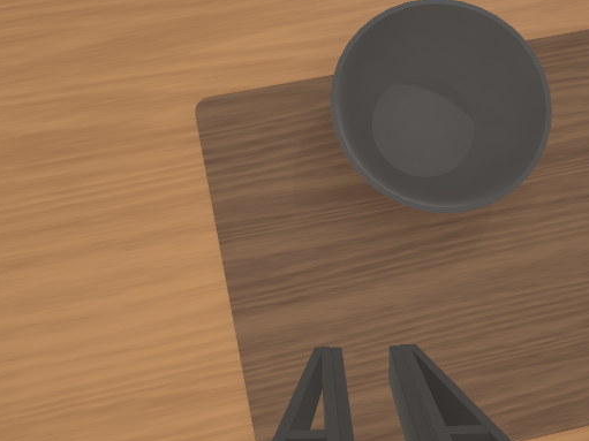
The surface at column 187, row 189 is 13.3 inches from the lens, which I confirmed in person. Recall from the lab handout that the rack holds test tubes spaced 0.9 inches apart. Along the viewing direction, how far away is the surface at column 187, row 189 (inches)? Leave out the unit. 13.3
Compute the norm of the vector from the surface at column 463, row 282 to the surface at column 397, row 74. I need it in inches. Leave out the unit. 5.9
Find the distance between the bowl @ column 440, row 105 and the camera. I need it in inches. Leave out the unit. 13.5
